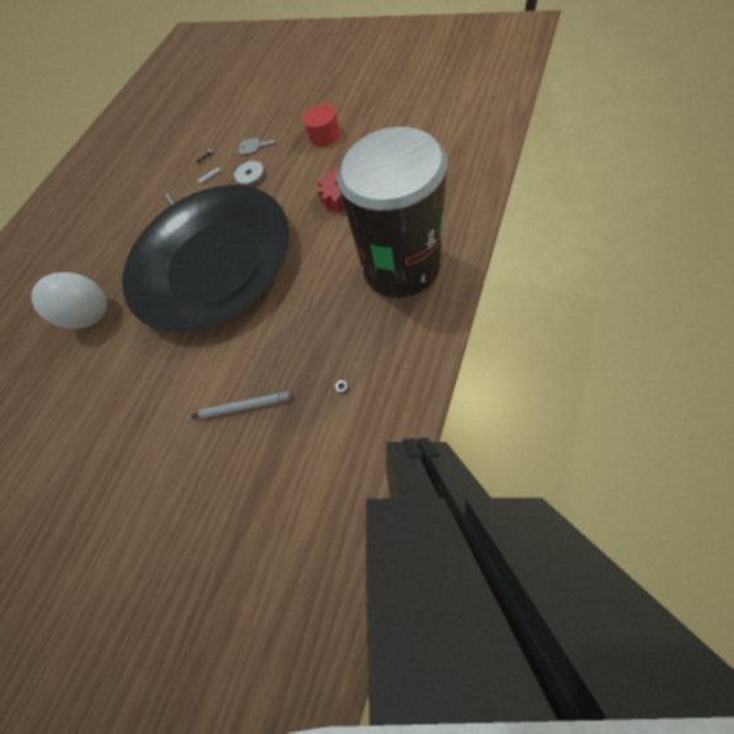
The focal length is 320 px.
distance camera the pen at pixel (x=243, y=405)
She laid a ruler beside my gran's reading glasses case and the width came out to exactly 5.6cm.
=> around 27.9cm
